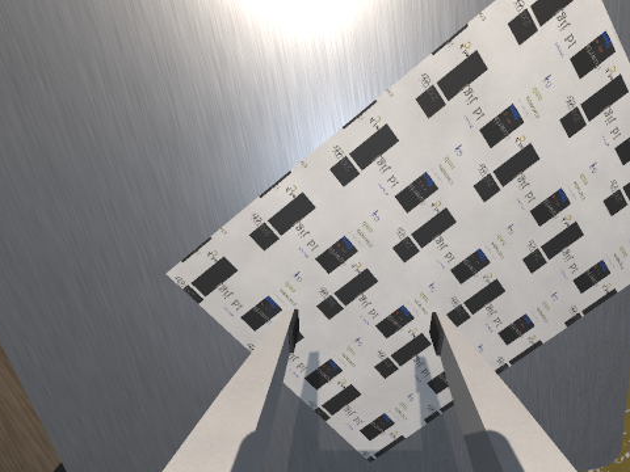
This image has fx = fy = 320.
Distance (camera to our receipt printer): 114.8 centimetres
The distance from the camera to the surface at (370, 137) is 18.7 centimetres.
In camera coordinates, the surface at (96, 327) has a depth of 22.7 centimetres.
